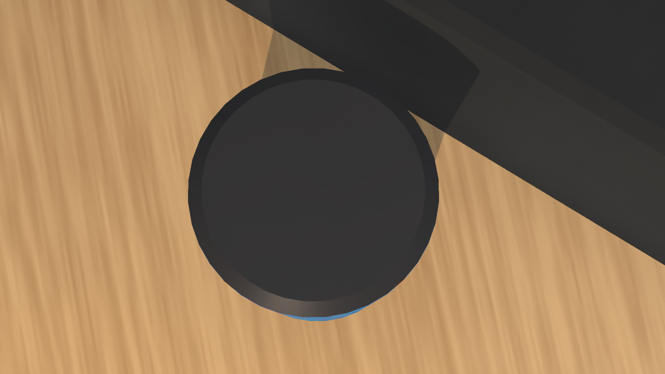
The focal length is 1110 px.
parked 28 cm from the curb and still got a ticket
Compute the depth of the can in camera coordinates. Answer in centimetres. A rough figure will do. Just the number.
29
